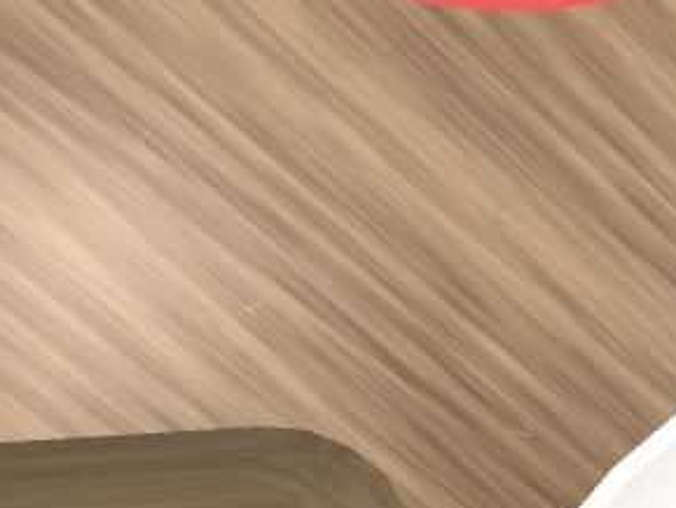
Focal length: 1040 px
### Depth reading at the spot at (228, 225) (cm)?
18.8

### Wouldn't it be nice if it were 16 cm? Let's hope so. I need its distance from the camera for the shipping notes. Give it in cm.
18.8

